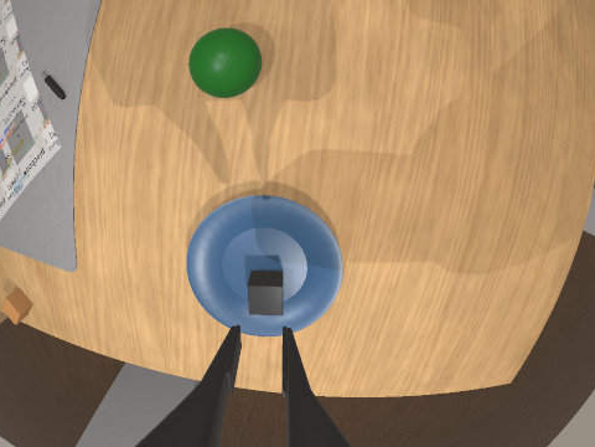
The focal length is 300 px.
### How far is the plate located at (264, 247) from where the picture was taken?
0.27 m

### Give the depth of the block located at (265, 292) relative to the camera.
0.249 m

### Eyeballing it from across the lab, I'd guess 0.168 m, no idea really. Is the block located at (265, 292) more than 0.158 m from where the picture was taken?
yes

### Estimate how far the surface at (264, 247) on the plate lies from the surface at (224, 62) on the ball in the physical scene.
0.162 m

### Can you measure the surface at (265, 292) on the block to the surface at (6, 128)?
0.366 m

